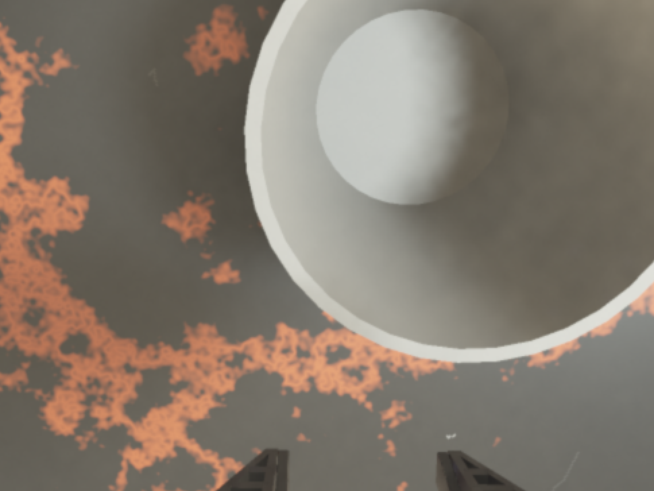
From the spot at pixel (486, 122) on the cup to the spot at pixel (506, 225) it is 39 mm.
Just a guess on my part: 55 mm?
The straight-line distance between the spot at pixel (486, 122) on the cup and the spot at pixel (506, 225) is 39 mm.
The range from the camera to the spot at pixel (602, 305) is 135 mm.
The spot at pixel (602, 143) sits 156 mm from the camera.
